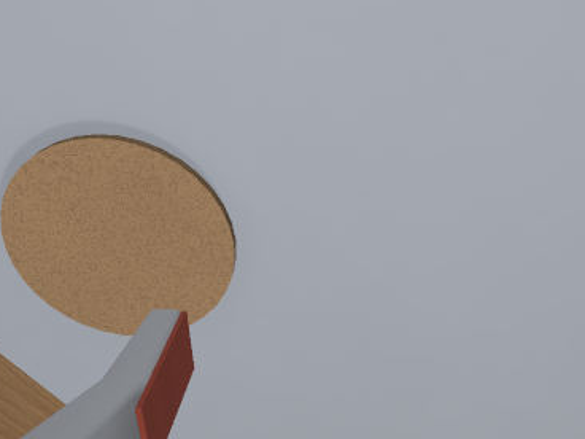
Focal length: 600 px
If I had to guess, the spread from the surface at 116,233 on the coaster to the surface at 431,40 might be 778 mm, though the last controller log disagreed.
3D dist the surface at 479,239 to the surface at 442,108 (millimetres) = 57
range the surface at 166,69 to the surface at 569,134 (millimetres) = 145
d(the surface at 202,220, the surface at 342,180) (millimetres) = 56
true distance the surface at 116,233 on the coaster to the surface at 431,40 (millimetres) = 139
